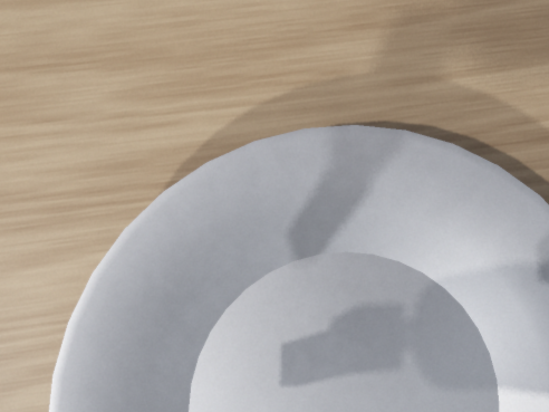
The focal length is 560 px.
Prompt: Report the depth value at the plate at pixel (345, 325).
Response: 7.5 inches.

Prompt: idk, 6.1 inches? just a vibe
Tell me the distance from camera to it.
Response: 7.5 inches.

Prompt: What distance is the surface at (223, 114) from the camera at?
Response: 7.8 inches.

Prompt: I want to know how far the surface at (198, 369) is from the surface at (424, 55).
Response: 5.3 inches.

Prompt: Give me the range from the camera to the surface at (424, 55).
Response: 8 inches.

